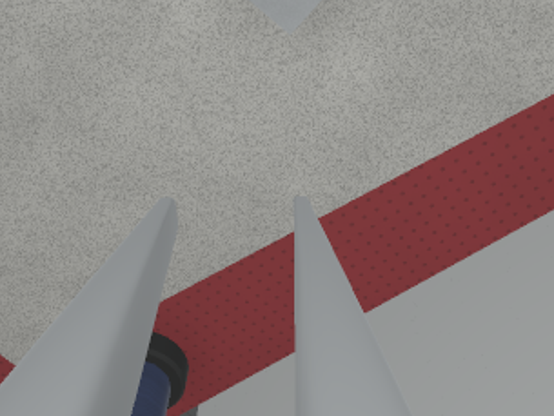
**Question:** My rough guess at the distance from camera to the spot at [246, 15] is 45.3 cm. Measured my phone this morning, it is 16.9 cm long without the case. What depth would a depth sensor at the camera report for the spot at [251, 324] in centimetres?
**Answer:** 48.1

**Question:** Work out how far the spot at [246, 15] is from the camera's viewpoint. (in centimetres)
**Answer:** 32.5

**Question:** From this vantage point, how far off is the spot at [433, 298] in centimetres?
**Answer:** 77.9

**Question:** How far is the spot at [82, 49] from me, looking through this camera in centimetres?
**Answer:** 33.9

